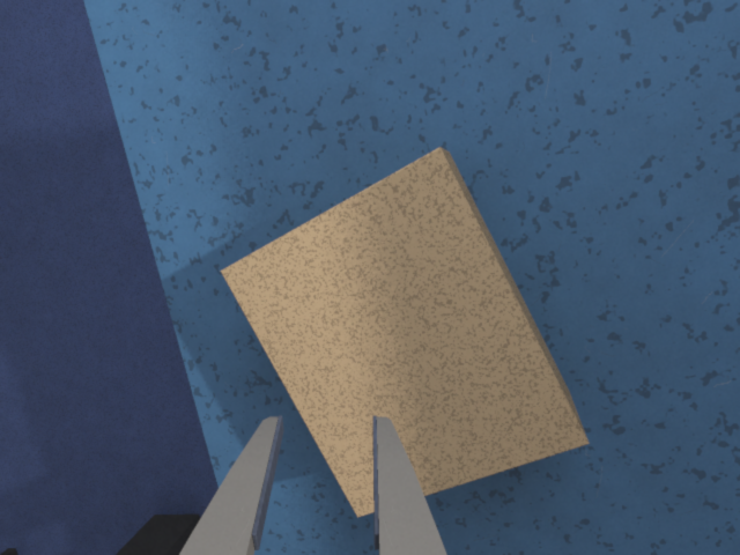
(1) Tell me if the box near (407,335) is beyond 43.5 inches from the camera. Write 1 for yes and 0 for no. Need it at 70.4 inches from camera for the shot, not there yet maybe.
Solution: 0
